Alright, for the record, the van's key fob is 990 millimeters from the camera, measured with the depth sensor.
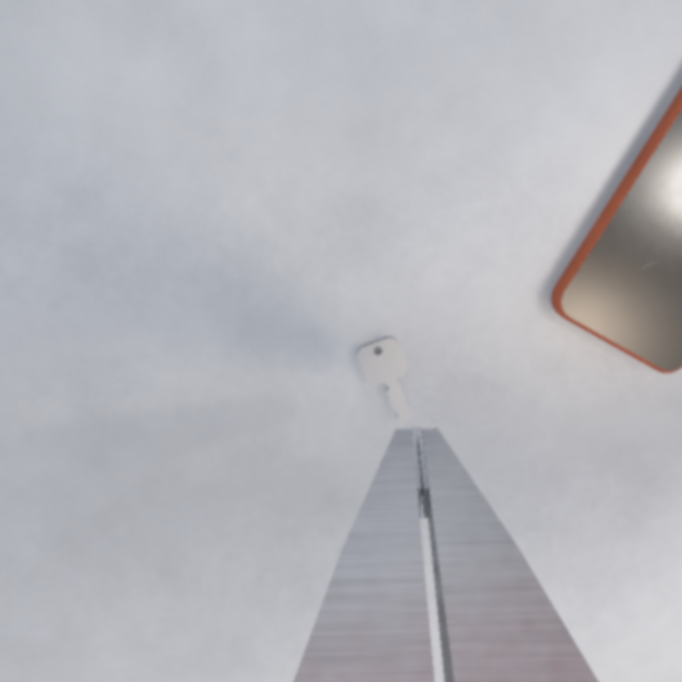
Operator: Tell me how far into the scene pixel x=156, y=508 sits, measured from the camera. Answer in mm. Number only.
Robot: 248
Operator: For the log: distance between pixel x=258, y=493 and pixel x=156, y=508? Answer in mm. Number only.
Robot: 46
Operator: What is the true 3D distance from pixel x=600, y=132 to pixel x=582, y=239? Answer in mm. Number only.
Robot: 44
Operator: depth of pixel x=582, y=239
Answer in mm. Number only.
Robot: 209
